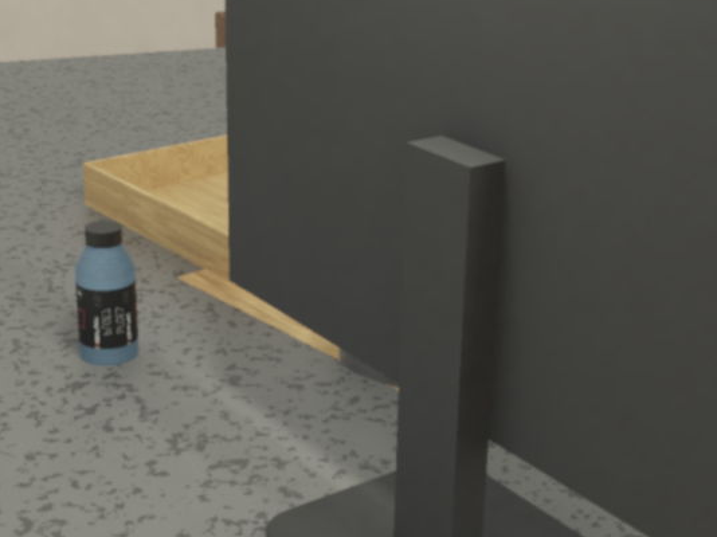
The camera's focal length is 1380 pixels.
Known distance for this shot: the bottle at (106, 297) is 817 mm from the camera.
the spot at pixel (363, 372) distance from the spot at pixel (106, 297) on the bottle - 158 mm
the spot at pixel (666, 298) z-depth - 493 mm
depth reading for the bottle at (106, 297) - 817 mm
